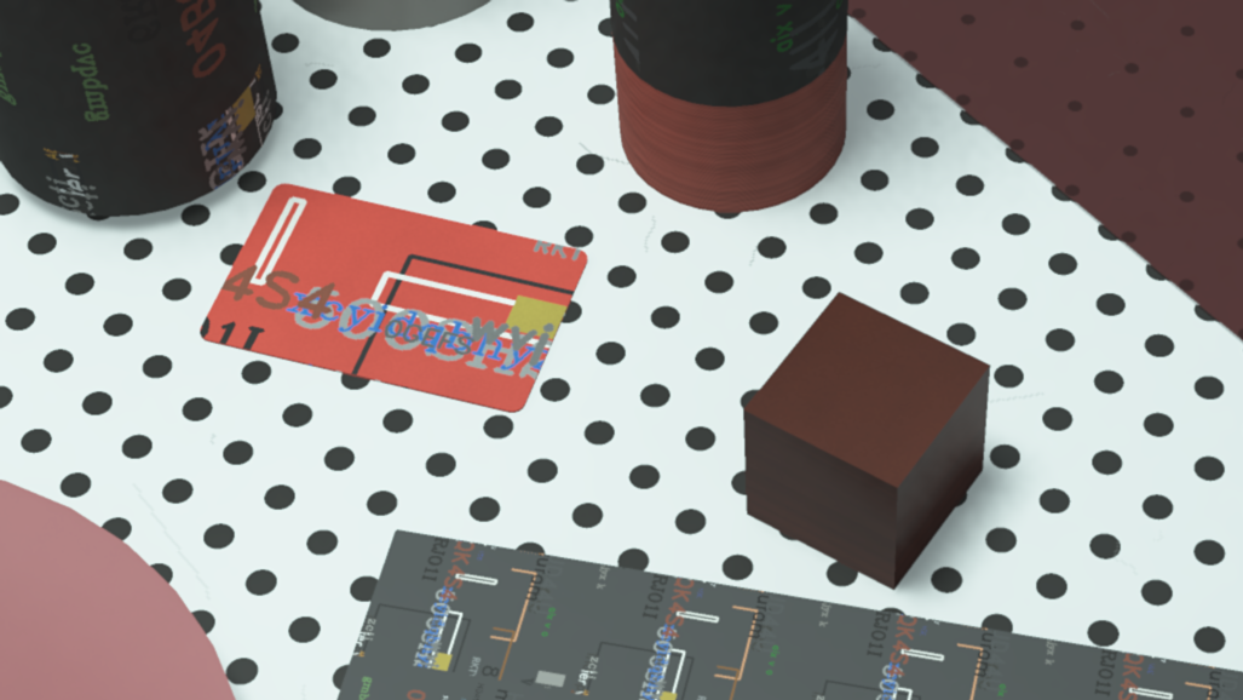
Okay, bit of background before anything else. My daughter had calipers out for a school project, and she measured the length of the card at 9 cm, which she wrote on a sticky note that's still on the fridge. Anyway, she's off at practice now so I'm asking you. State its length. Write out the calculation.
Actual size = 9.0 cm (as stated)
So the length is 9.0 cm.
